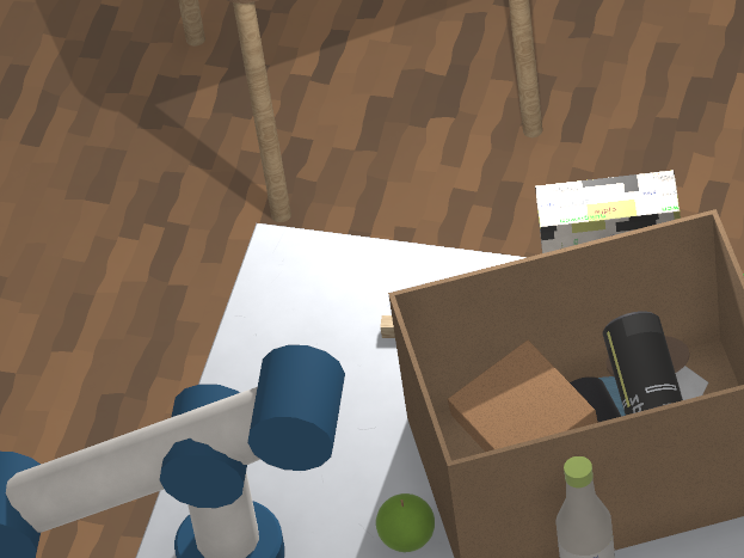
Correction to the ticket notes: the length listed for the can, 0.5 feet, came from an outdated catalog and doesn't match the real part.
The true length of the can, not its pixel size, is 0.4 feet.
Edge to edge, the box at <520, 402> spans 0.4 feet.
